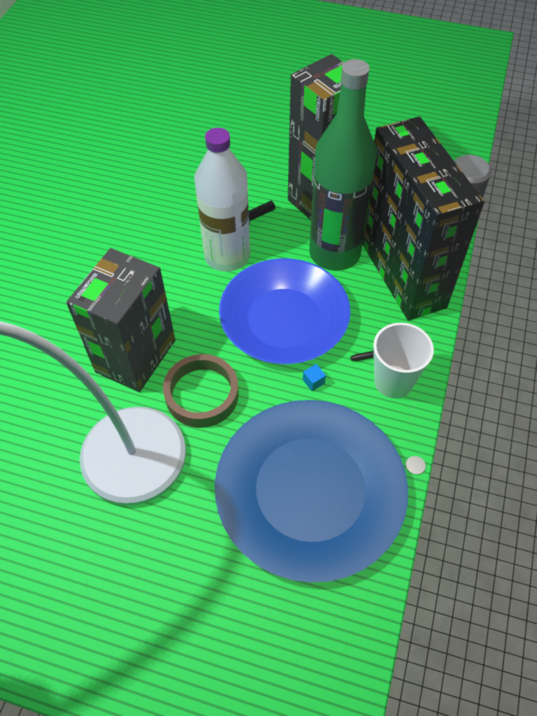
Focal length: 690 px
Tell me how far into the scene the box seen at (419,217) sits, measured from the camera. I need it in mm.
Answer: 821
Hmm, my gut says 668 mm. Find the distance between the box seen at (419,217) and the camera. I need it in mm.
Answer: 821
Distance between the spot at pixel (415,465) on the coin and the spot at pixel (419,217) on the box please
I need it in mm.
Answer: 294
